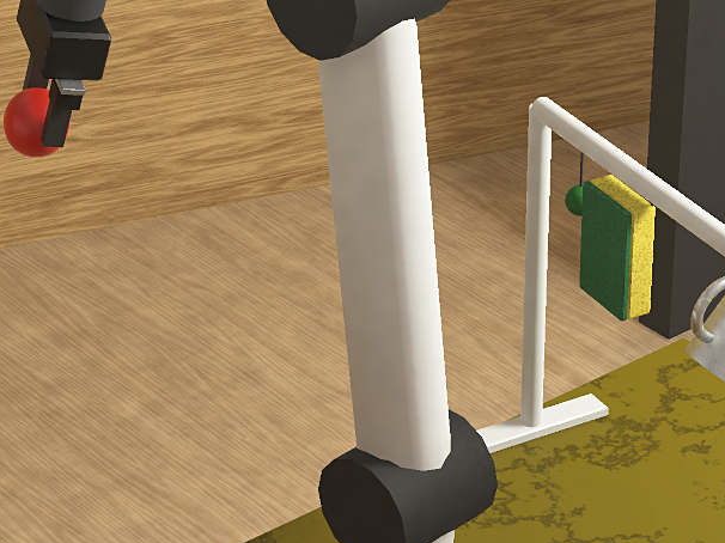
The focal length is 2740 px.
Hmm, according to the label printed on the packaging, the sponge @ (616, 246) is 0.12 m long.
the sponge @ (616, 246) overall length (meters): 0.12
